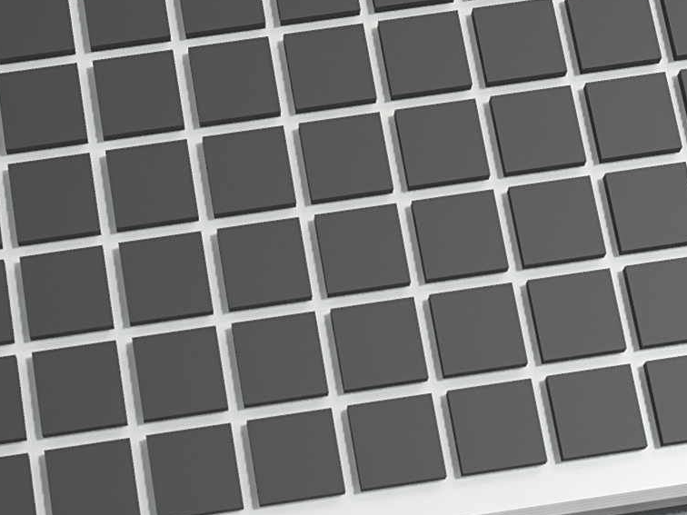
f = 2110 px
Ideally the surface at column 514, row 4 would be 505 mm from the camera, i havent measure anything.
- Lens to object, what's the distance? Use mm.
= 420
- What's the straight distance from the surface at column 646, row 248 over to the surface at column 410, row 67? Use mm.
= 58
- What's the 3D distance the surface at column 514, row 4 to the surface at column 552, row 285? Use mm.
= 59
